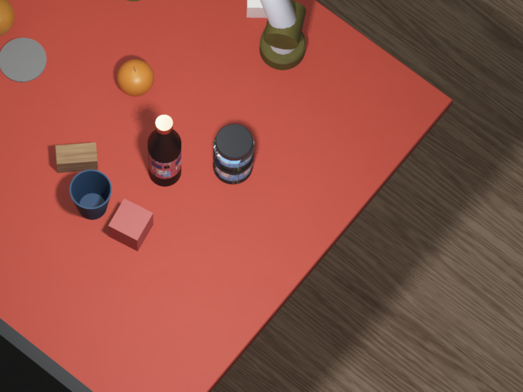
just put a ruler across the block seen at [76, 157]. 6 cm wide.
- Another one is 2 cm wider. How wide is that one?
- 8 cm
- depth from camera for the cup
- 533 cm
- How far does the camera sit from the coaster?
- 544 cm
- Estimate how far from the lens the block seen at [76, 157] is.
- 531 cm
